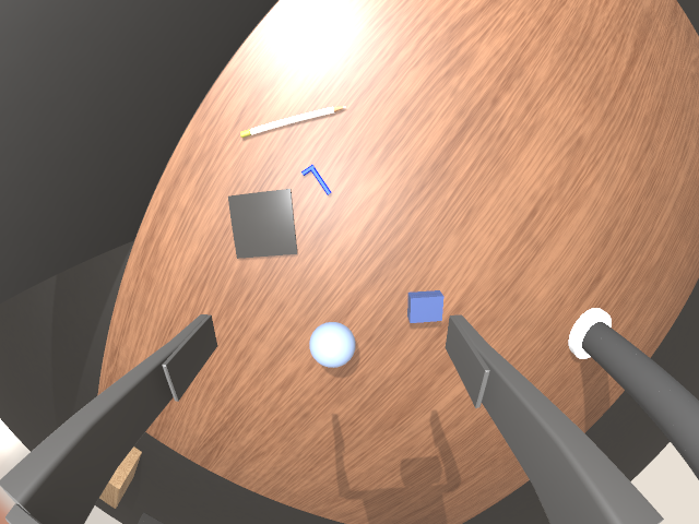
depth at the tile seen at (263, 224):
34.6 cm
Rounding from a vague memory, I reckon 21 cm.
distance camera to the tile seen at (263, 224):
34.6 cm
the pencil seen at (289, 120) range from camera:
30.8 cm
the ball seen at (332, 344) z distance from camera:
33.7 cm
